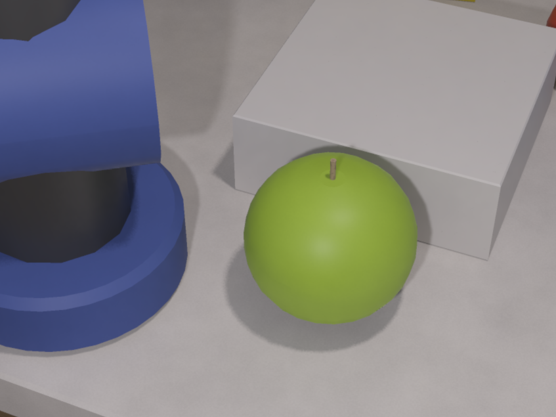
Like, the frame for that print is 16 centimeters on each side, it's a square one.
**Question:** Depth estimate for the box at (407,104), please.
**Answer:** That's 56.2 centimeters.

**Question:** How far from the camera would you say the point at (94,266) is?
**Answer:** It's 50.3 centimeters away.

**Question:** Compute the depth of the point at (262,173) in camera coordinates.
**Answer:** It's roughly 57.4 centimeters from the lens.

